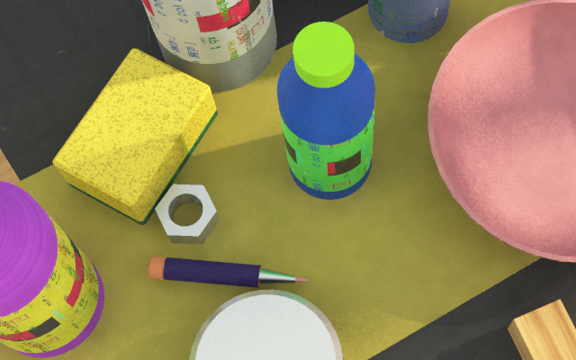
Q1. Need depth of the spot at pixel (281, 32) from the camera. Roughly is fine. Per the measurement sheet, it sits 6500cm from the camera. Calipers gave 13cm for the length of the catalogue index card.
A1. 6500cm can't be right. It looks like about 66cm.

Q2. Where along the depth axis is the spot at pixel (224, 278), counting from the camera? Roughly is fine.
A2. 60cm

